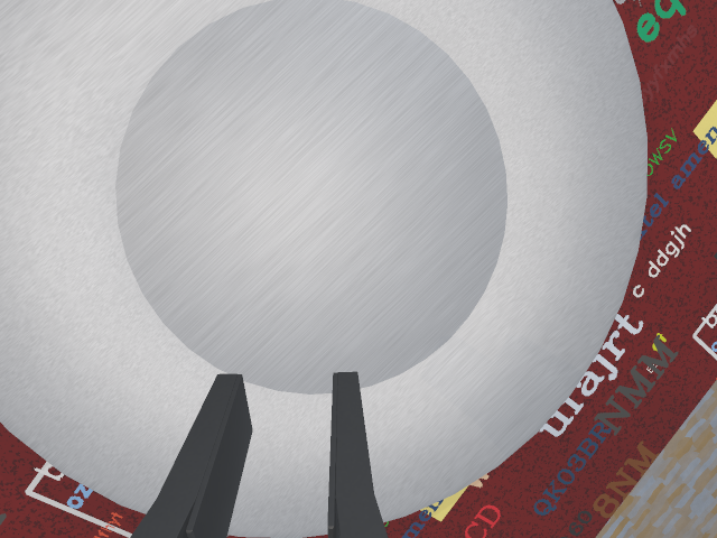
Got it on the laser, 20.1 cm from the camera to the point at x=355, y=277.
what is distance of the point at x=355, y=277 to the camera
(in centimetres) 20.1
